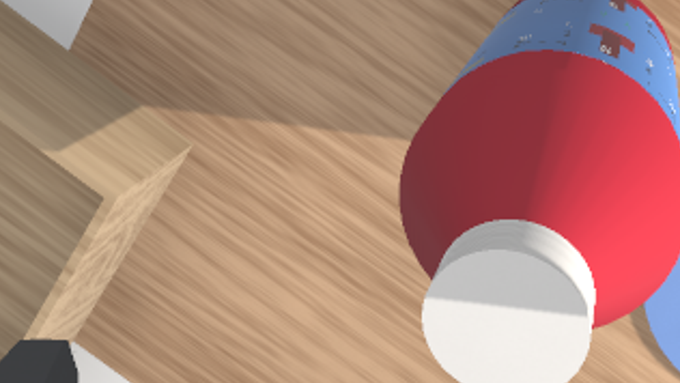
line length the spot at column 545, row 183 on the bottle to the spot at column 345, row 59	0.176 meters
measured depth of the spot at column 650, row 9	0.297 meters
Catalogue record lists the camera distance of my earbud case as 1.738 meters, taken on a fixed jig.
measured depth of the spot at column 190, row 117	0.369 meters
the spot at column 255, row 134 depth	0.362 meters
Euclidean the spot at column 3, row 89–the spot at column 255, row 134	0.093 meters
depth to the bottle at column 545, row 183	0.173 meters
